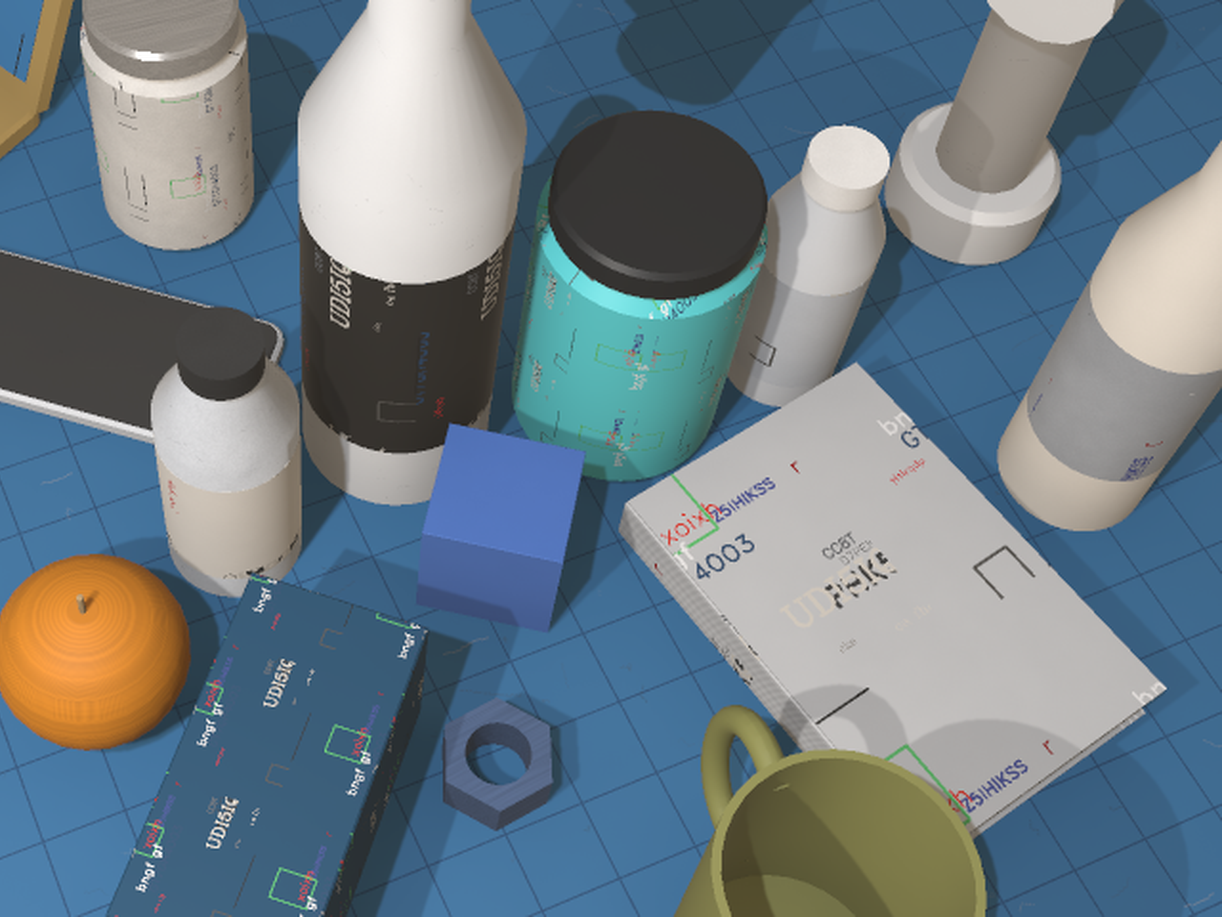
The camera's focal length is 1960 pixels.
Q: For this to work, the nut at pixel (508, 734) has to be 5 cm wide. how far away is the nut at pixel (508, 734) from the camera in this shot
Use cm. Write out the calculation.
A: Real size ≈ 3.9 cm
Endpoints: (443, 764), (550, 764)
Size in pixels = 550 - 443 = 107 px
Depth = focal length * real size / size in pixels = 1960 * 3.9 / 107 = 71.4 cm
